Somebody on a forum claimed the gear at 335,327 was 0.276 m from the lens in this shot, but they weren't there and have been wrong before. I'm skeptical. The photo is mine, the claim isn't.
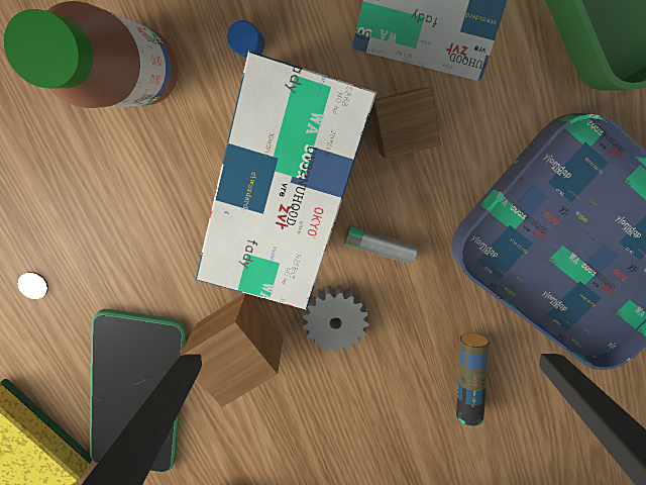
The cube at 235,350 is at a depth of 0.294 m.
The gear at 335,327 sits 0.327 m from the camera.
